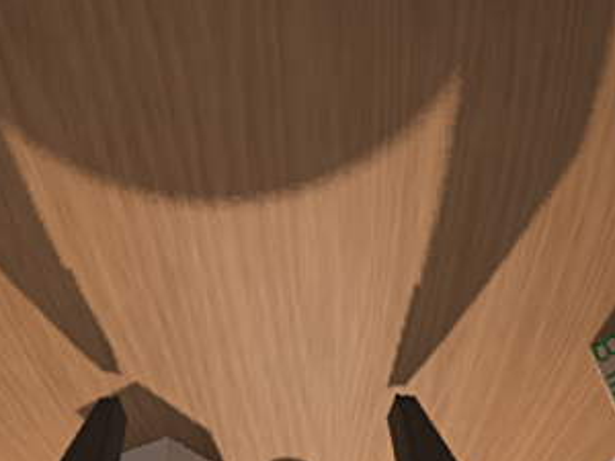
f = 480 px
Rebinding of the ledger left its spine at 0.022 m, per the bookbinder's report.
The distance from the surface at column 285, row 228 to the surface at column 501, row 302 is 0.056 m.
